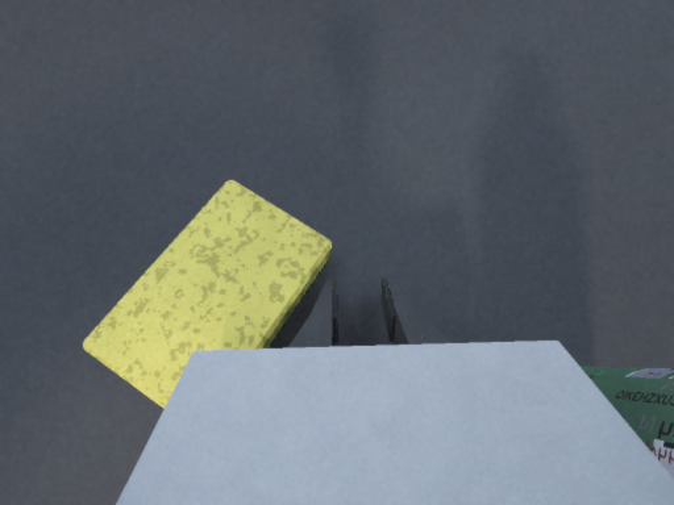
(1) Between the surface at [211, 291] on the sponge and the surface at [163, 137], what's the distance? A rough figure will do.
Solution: 4 inches
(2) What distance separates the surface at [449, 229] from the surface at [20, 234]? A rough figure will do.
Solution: 9 inches
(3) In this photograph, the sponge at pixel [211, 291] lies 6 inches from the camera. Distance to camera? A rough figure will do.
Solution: 6 inches
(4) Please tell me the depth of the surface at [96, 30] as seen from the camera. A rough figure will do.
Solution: 9 inches
